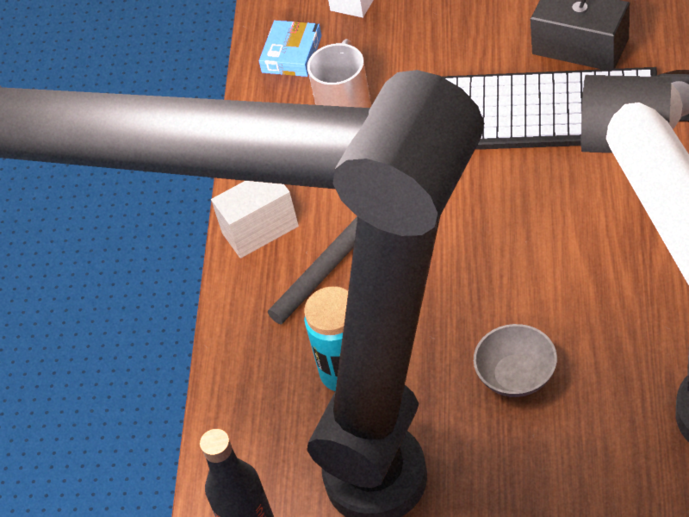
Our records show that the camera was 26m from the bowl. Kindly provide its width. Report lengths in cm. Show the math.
26m can't be right, so I'll go by the picture.
Distance ≈ 178.7 cm
Opposite edges: (488, 386), (542, 333)
Span in pixels = √((542 - 488)² + (386 - 333)²) = 76 px
Focal length ≈ 1490 px
Physical span = distance × span in pixels / focal length = 178.7 × 76 / 1490 = 9.1 cm
